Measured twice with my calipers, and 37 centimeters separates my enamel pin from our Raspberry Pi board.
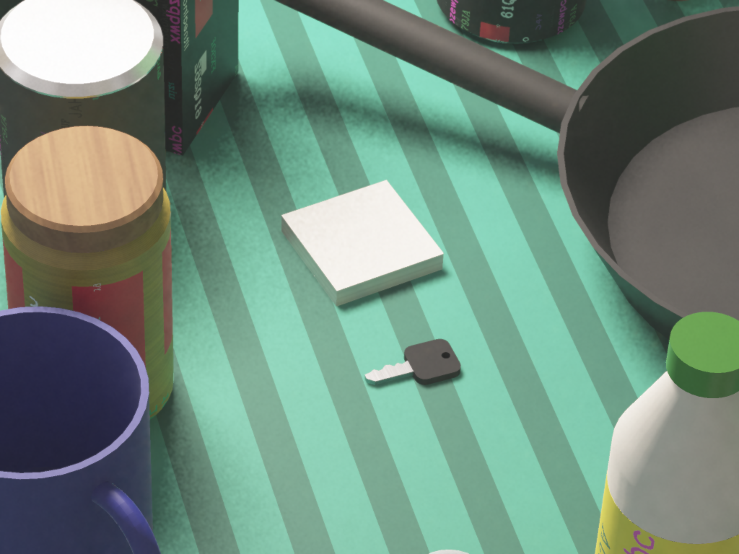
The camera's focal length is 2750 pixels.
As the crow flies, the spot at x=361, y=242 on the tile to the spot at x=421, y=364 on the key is 7 centimeters.
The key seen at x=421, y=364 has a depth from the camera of 121 centimeters.
